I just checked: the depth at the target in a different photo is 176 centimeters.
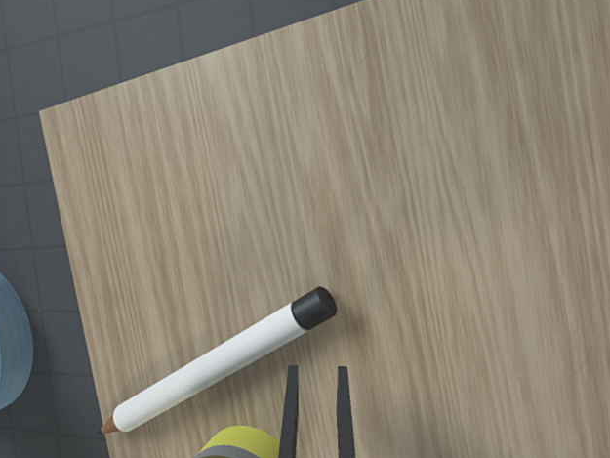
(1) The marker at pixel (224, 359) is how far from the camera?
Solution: Close to 17 centimeters.
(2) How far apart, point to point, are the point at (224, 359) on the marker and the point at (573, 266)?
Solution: approx 13.6 centimeters
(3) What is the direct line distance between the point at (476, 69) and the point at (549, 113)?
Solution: Looks like 2.8 centimeters.
